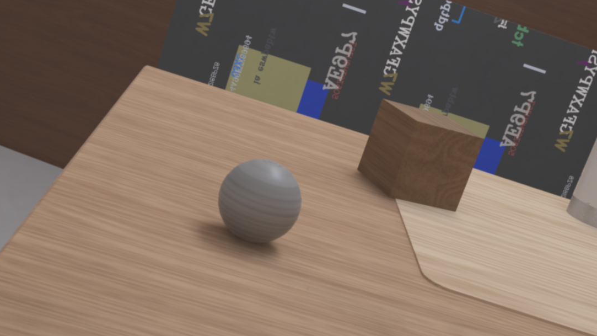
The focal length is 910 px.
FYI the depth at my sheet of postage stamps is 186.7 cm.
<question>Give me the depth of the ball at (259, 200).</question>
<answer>41.3 cm</answer>
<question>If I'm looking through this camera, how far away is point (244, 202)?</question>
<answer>41.4 cm</answer>
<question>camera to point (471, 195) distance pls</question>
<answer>69.8 cm</answer>
